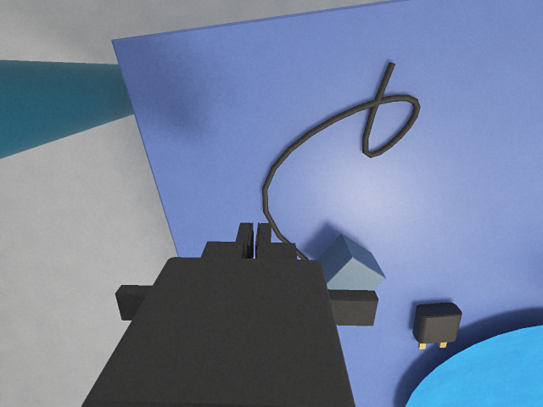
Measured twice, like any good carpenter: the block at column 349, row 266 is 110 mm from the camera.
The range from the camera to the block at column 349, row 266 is 110 mm.
